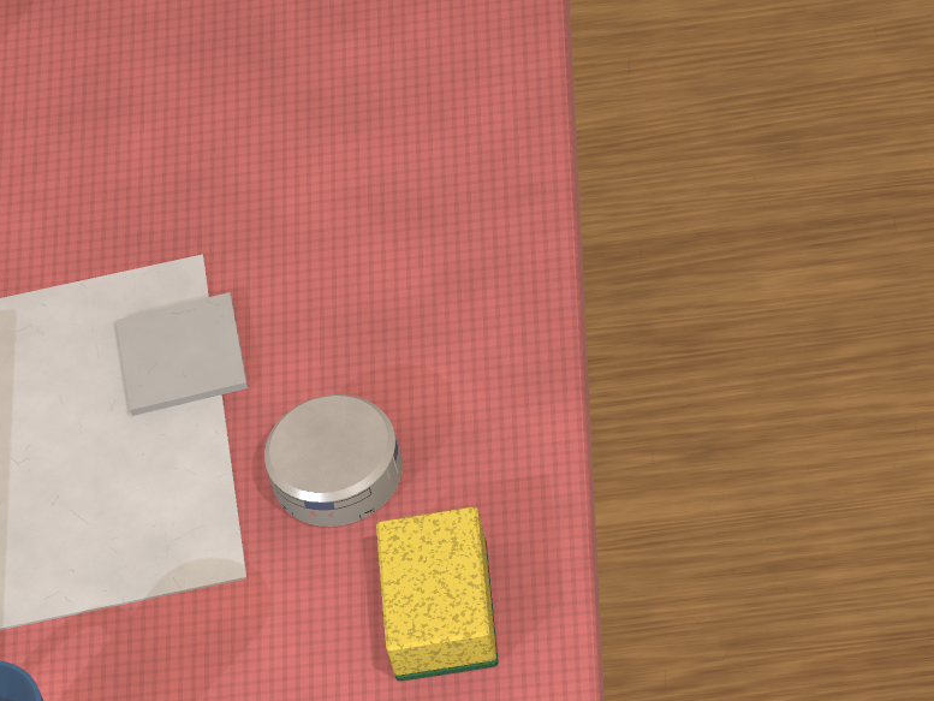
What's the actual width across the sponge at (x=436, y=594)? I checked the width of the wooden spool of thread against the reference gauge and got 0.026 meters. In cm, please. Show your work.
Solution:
Depth ≈ 292.5 cm
Opposite edges: (382, 599), (491, 588)
Size in the image = √((491 - 382)² + (599 - 588)²) = 110 px
Focal length ≈ 4730 px
Real size = depth · size in the image / focal length = 292.5 · 110 / 4730 = 6.8 cm
